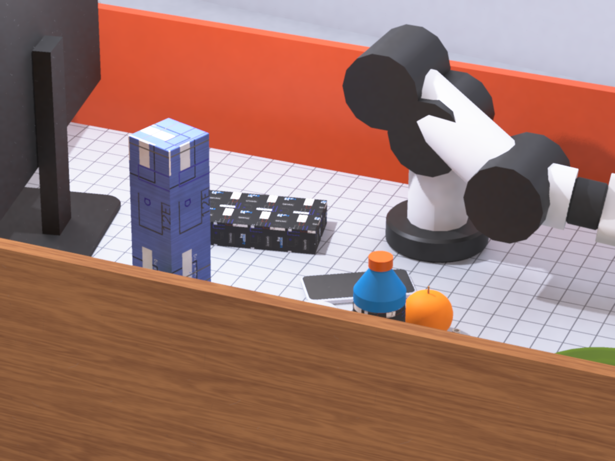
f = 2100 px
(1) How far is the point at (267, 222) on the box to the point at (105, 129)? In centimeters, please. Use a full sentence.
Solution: The direct distance between the point at (267, 222) on the box and the point at (105, 129) works out to 46 centimetres.
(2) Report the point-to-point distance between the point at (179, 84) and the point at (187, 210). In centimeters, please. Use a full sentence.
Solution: The straight-line distance between the point at (179, 84) and the point at (187, 210) is 59 centimetres.
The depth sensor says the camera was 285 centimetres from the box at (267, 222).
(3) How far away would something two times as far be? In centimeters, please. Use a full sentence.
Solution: It works out to 570 centimetres.
